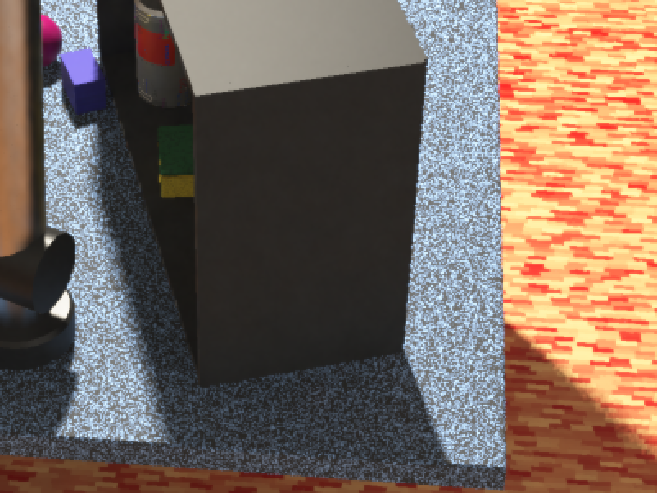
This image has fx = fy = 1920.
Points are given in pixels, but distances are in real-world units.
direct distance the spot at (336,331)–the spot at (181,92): 0.38 m
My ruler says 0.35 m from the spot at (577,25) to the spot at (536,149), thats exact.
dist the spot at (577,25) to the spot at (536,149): 0.35 m
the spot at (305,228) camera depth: 1.62 m
